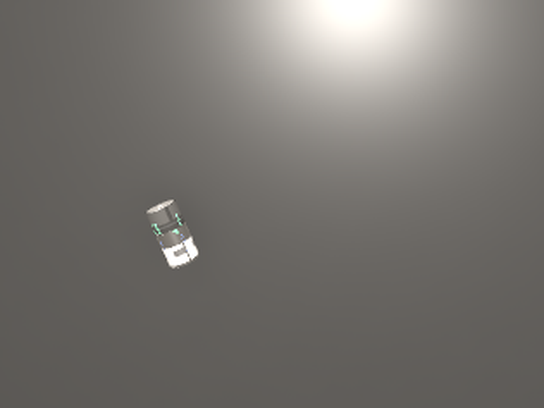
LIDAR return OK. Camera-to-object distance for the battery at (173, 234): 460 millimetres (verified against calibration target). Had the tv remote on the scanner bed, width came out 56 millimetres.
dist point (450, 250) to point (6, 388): 543 millimetres
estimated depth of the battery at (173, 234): 460 millimetres
